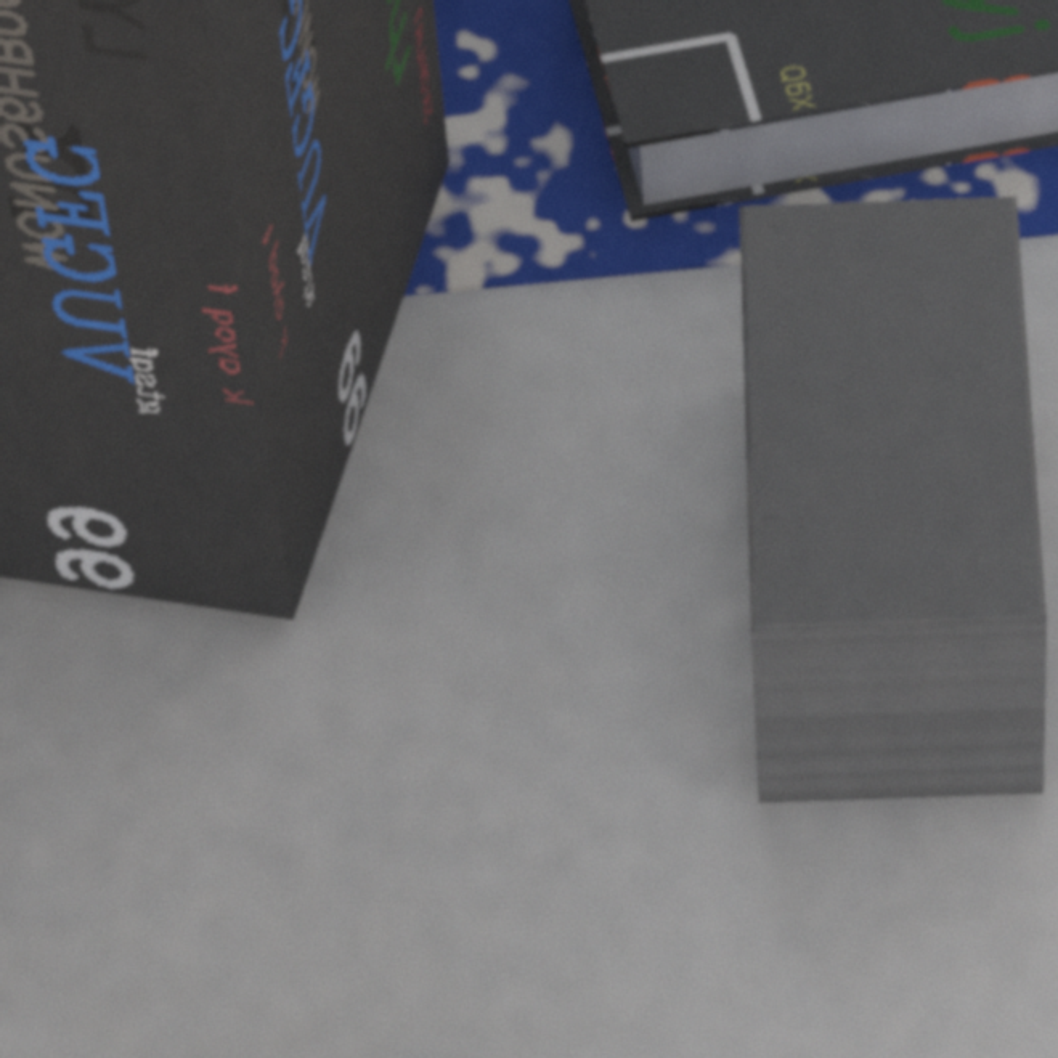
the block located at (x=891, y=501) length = 70mm
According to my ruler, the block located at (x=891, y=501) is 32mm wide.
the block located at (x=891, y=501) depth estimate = 625mm
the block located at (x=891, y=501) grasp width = 32mm
